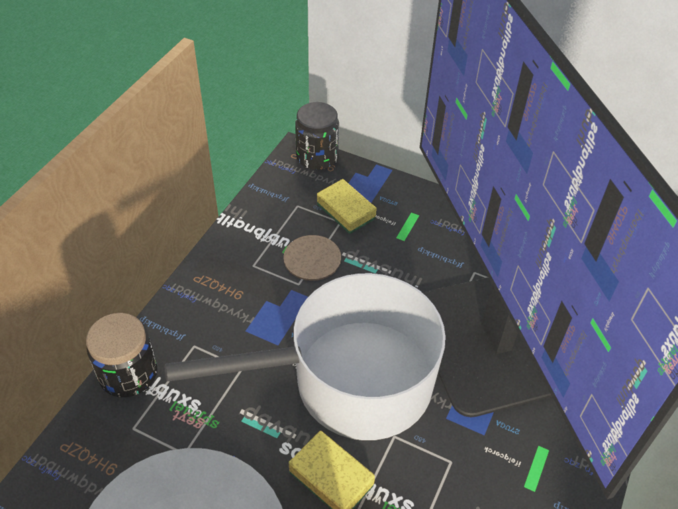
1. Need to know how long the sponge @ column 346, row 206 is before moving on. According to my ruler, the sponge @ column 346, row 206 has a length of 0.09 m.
0.09 m
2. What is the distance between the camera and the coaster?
1.2 m
